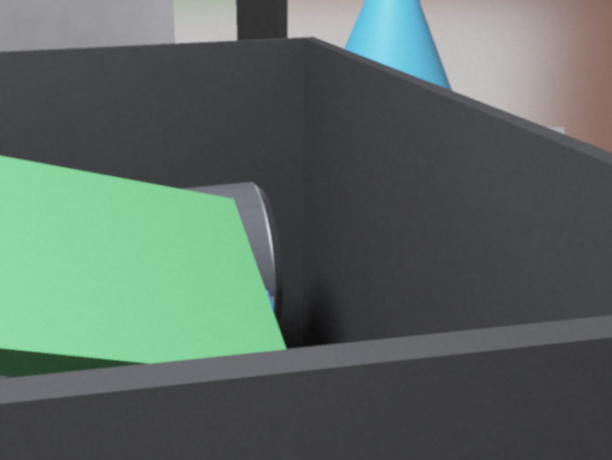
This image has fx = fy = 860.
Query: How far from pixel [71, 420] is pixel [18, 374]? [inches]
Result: Approximately 4.5 inches
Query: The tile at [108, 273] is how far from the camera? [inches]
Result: Approximately 9.8 inches
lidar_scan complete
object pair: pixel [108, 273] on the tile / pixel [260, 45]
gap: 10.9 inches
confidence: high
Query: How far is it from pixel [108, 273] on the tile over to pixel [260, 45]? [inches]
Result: 10.9 inches
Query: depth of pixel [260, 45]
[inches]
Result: Approximately 19.6 inches
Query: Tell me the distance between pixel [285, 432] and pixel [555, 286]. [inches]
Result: Approximately 6 inches
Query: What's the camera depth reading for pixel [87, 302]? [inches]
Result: Approximately 9.3 inches
